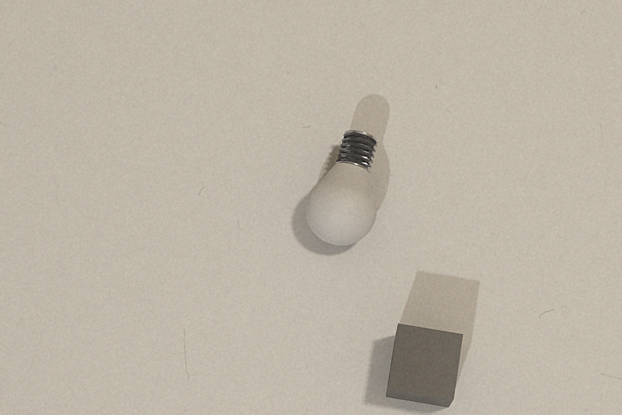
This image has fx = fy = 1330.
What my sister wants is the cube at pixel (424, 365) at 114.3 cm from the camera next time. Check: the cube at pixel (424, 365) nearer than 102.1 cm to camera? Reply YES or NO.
YES
